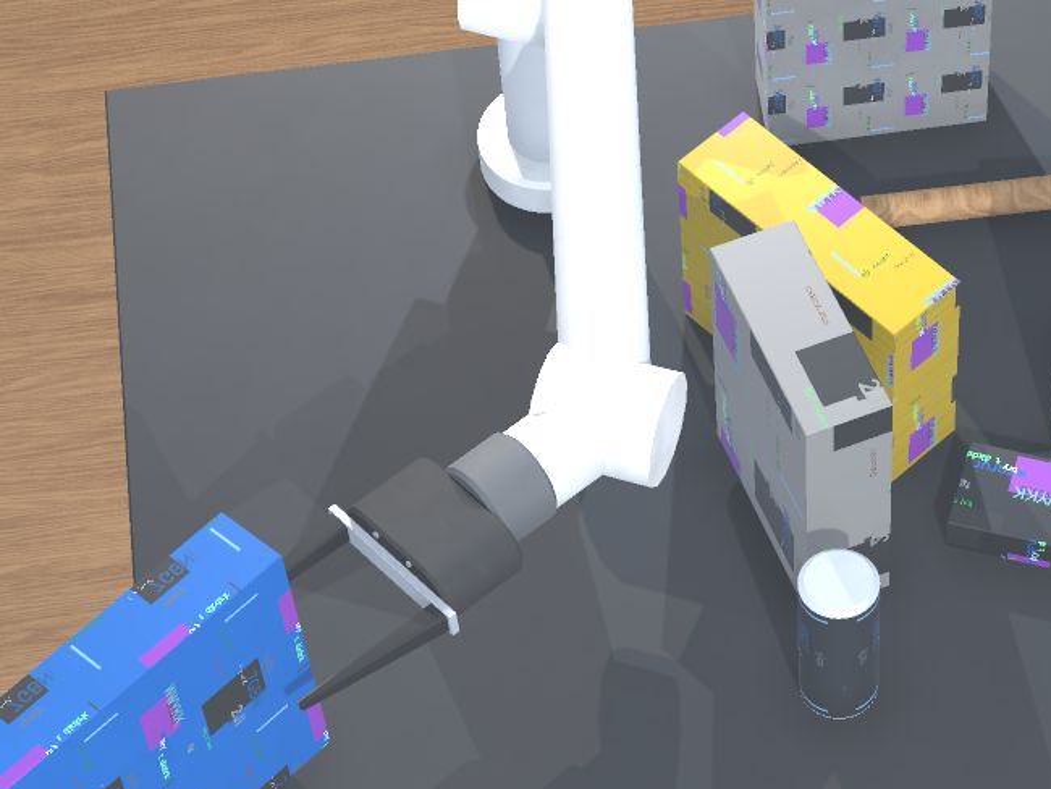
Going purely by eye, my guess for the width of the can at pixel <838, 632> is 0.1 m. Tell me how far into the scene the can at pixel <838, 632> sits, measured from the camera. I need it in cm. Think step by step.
Actual size ≈ 5.1 cm
Edges: (799, 633), (878, 633)
Size in the image = 878 − 799 = 79 px
Focal length ≈ 4000 px
Depth = focal length × actual size / size in the image = 4000 × 5.1 / 79 = 258.2 cm
